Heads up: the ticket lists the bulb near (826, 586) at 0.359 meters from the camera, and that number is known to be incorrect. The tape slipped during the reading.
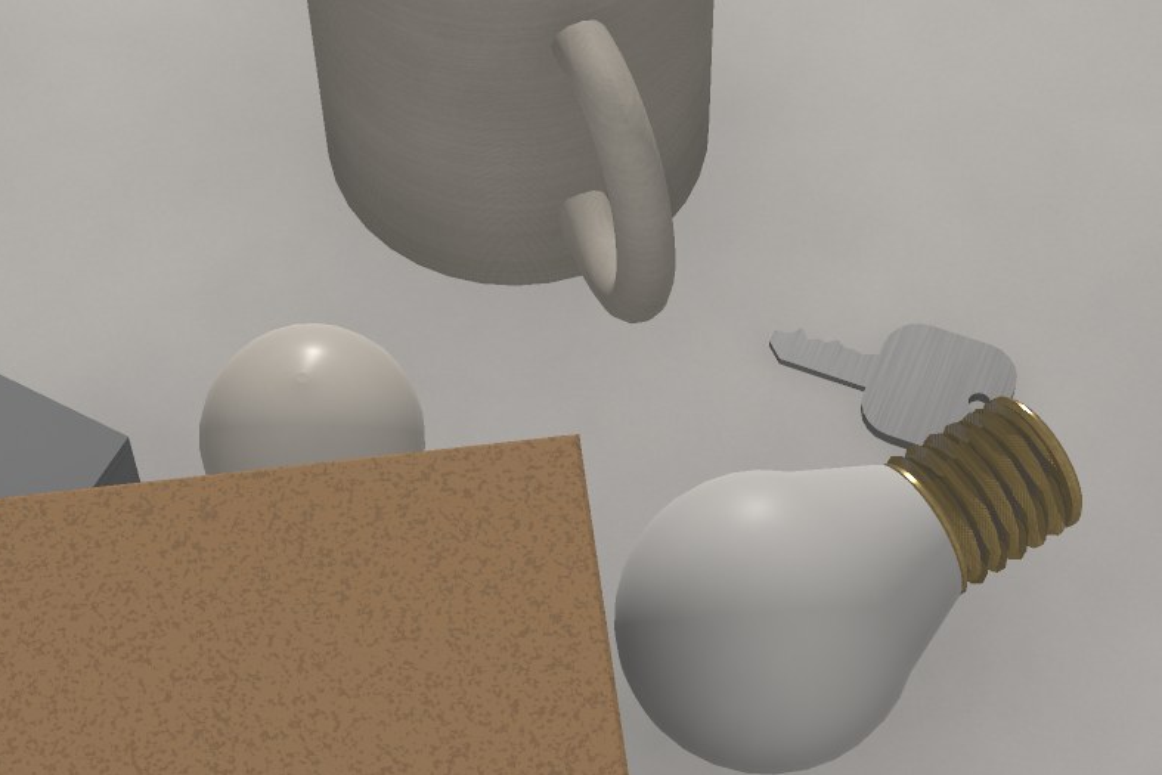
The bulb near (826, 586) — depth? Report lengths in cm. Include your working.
Actual span ≈ 4.1 cm
Opposite edges: (744, 471), (925, 647)
Span in the image = √((925 − 744)² + (647 − 471)²) = 252 px
Focal length ≈ 3040 px
Distance from the camera = focal length × actual span / span in the image = 3040 × 4.1 / 252 = 49.5 cm
